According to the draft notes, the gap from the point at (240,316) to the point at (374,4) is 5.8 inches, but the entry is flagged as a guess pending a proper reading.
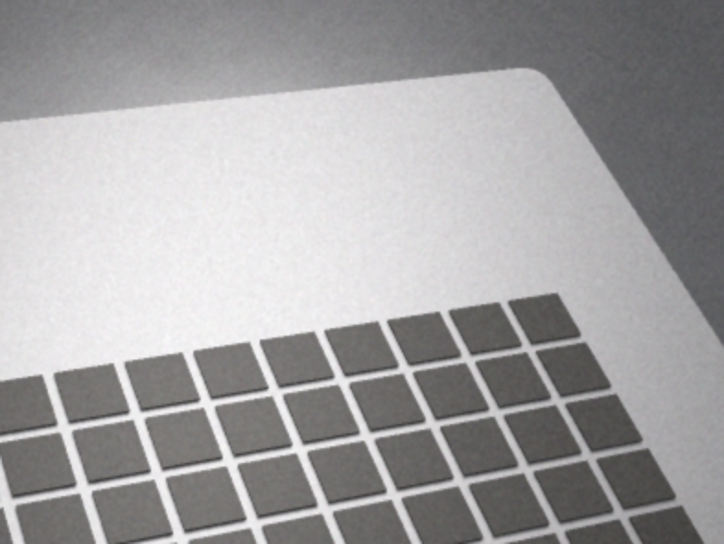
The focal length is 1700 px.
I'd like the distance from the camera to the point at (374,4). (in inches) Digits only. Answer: 23.3
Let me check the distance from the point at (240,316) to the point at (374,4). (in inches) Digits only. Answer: 6.7
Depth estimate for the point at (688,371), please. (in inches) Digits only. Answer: 19.1
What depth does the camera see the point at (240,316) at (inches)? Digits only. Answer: 18.3
